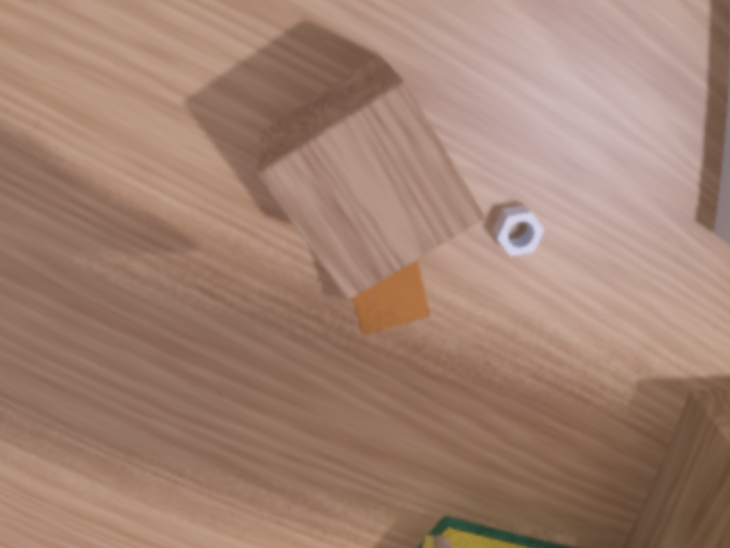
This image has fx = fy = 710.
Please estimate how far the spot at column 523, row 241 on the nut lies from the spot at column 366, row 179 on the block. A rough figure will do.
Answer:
My estimate is 7 cm.
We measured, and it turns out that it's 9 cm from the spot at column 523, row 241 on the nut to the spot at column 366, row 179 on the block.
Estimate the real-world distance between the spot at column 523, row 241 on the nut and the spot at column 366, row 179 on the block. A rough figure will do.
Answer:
Straight line: 9 cm.
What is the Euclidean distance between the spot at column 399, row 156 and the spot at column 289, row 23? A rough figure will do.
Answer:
It comes to 7 cm.
